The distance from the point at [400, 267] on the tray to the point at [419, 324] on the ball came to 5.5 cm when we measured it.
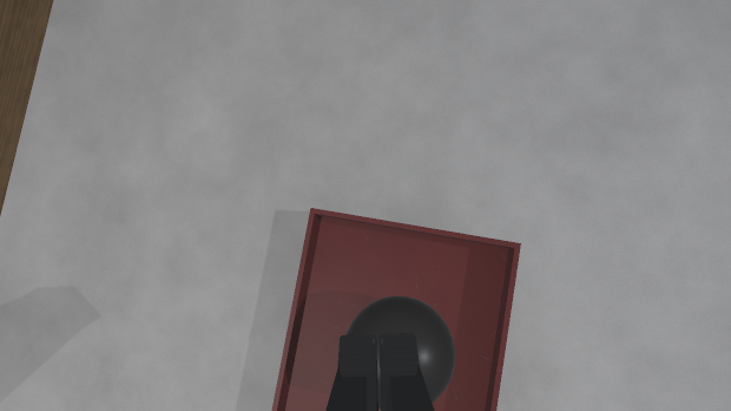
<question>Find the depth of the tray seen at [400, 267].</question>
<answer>about 25 cm</answer>
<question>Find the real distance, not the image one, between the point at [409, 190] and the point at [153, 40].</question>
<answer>about 20.4 cm</answer>
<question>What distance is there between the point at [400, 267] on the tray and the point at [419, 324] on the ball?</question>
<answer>5.5 cm</answer>
